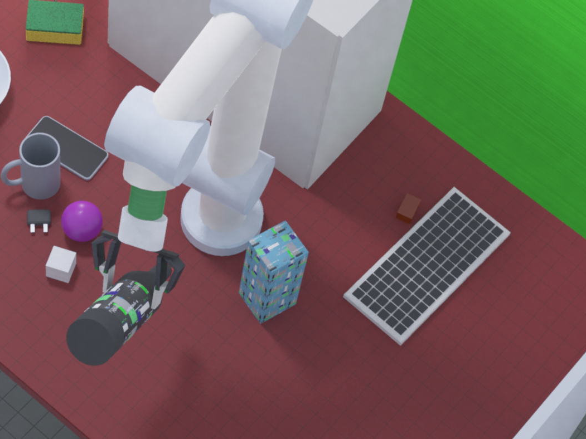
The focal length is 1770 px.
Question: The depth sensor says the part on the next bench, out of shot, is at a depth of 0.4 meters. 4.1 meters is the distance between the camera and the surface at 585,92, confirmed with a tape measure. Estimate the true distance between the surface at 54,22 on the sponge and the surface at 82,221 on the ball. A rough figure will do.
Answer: 0.5 meters

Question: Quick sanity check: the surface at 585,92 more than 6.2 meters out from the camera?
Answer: No

